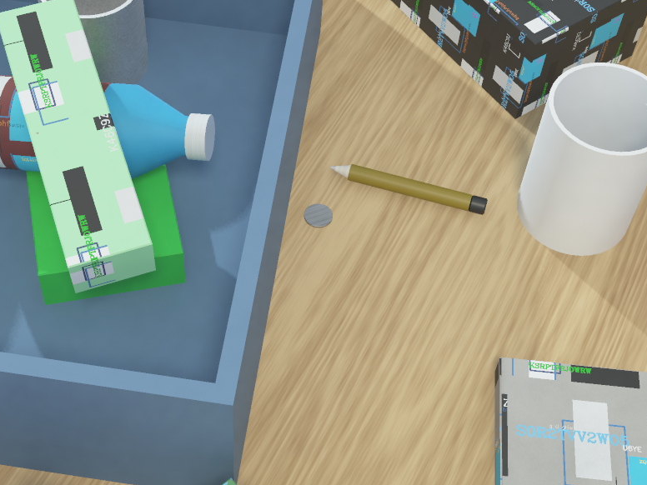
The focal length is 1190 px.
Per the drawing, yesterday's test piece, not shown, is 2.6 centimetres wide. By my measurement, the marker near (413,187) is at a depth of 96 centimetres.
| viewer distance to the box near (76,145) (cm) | 78.9 |
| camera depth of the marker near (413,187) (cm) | 96 |
